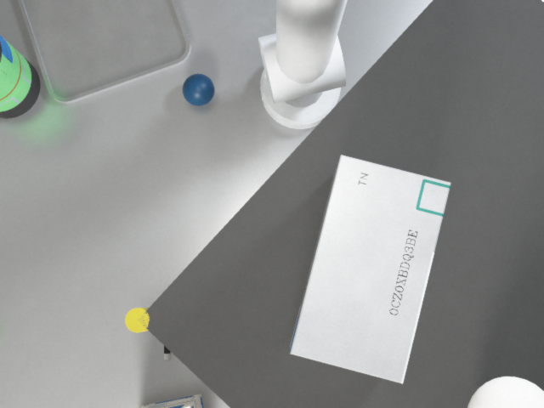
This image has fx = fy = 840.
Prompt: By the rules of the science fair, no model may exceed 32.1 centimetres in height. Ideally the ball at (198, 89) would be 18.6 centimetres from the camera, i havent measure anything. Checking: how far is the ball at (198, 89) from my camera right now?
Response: 109.8 centimetres

